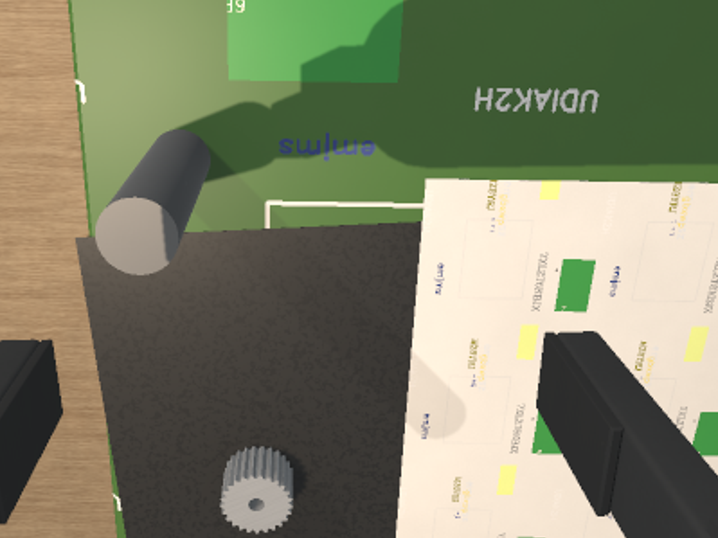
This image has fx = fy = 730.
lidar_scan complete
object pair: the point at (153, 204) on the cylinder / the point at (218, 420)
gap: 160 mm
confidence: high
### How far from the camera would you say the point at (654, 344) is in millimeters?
about 337 mm

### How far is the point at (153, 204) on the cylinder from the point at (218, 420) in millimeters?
160 mm

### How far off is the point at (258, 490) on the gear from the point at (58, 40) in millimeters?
about 697 mm

